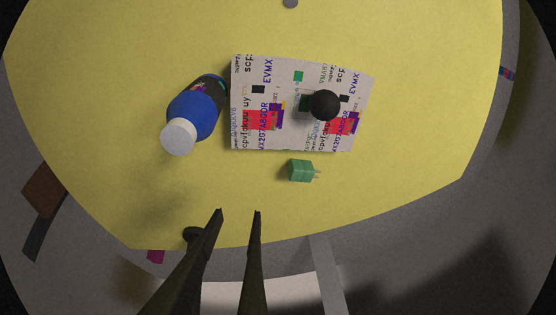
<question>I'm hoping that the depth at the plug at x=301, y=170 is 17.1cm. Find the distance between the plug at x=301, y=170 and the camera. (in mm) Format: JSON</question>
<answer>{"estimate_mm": 298}</answer>
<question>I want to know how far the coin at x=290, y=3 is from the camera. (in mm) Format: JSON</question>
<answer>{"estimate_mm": 169}</answer>
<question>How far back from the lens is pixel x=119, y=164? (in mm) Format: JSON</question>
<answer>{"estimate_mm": 283}</answer>
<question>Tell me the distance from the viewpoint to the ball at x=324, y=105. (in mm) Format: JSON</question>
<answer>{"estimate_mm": 196}</answer>
